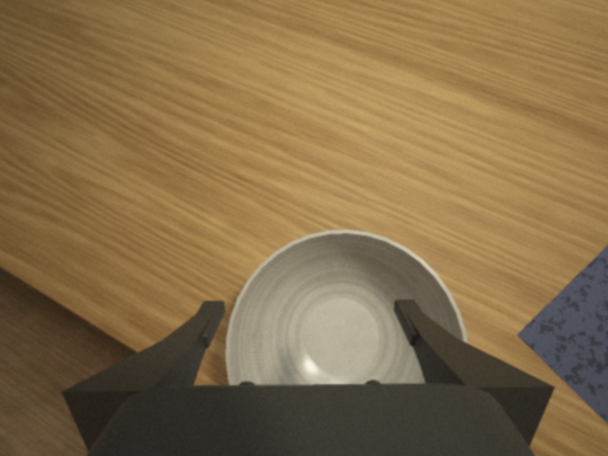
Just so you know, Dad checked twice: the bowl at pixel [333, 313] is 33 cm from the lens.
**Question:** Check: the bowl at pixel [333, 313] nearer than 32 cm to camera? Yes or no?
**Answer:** No.

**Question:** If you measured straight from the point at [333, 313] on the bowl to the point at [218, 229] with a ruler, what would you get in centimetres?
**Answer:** 18 cm.

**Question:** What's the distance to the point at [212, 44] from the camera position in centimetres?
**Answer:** 46 cm.

